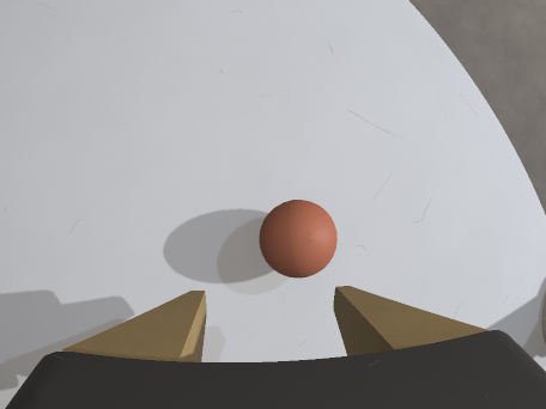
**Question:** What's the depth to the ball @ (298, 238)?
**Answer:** Maybe 149mm.

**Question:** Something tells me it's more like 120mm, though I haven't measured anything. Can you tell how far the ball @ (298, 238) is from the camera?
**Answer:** That's 149mm.

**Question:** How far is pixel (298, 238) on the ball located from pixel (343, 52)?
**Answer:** Around 145mm, point to point.

